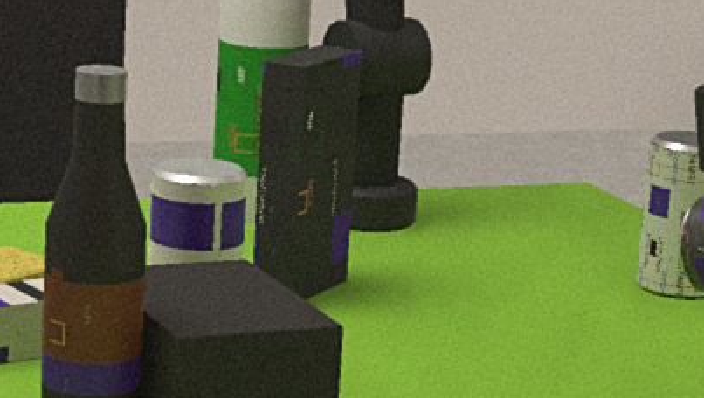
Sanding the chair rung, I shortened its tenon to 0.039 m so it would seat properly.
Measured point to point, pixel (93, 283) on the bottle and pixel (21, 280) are 0.31 m apart.
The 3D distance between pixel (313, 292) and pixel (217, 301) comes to 0.31 m.
